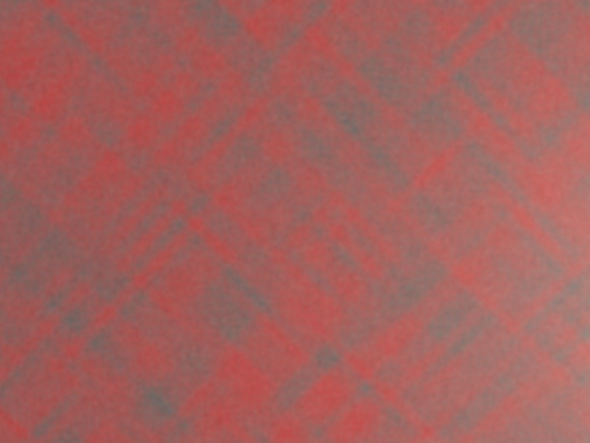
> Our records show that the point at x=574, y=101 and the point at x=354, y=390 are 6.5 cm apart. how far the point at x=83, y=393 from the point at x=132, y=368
1.1 cm.
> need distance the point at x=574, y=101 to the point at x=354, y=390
6.5 cm.
